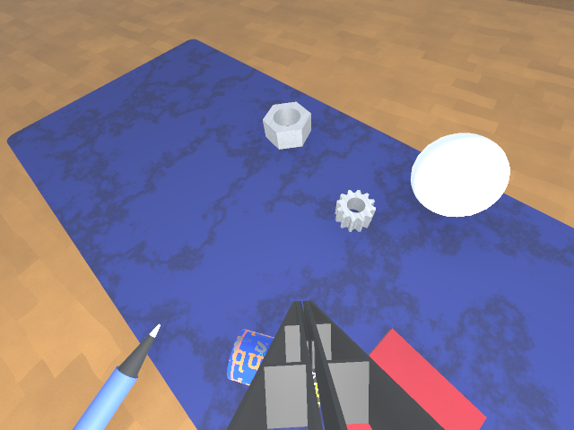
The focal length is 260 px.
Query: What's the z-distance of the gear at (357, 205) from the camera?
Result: 0.201 m
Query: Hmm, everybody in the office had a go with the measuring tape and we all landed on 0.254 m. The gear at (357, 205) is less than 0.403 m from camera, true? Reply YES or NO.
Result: YES
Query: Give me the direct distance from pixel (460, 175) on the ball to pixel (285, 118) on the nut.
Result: 0.202 m
